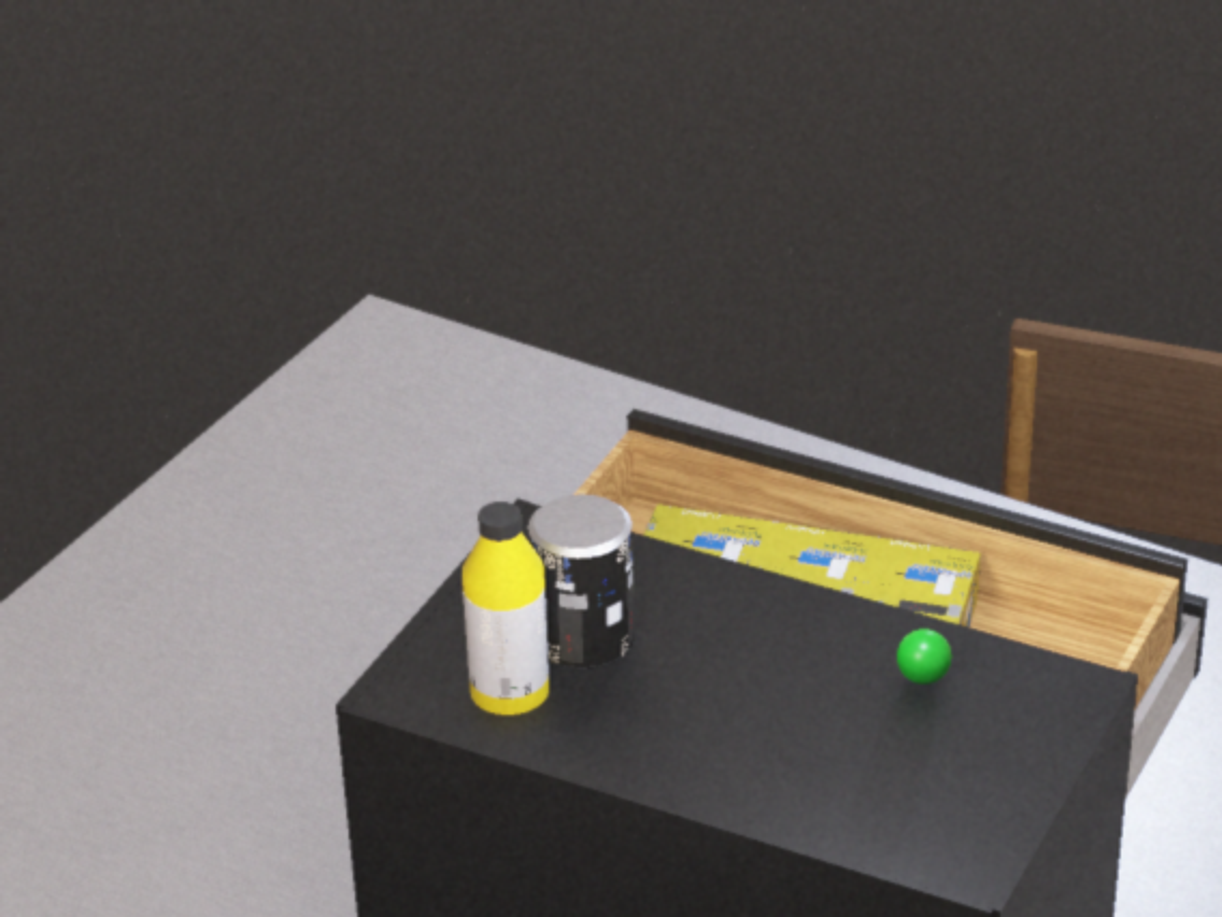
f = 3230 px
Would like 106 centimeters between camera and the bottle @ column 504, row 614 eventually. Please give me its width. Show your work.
Depth ≈ 227.8 cm
Edges: (466, 610), (543, 606)
Apparent size = √((543 − 466)² + (610 − 606)²) = 77 px
True size = depth × apparent size / focal length = 227.8 × 77 / 3230 = 5.4 cm
